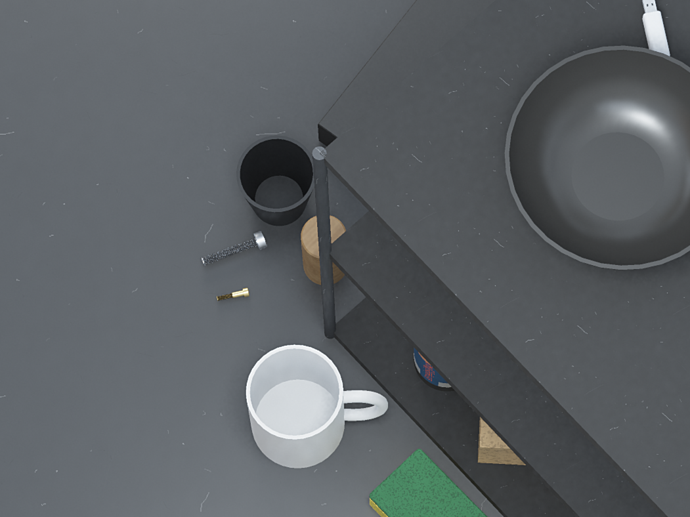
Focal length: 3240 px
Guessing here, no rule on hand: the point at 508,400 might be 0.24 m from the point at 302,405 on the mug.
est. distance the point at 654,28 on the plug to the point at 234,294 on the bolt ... 0.6 m
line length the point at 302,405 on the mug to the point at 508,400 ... 0.31 m
